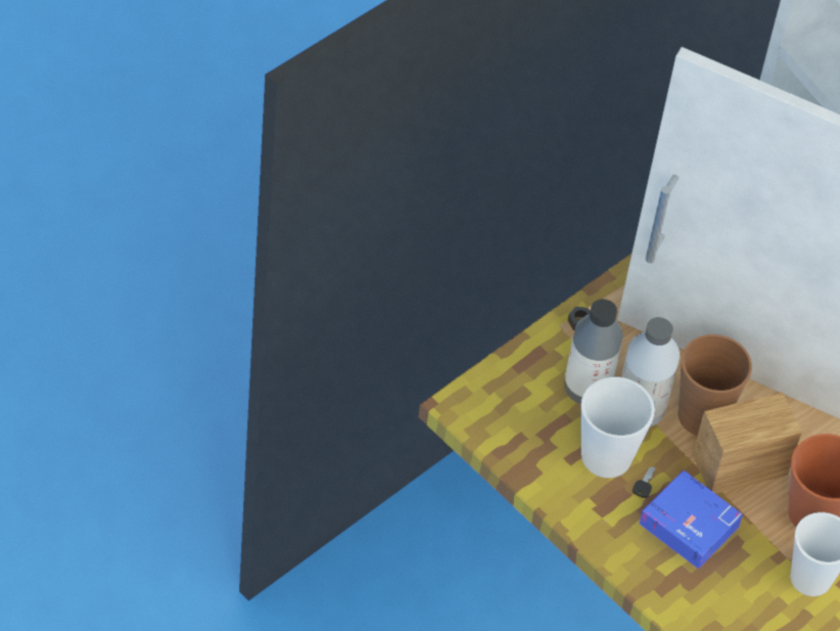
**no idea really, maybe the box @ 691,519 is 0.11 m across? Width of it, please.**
about 0.09 m

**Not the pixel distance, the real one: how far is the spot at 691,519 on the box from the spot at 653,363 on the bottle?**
about 0.18 m

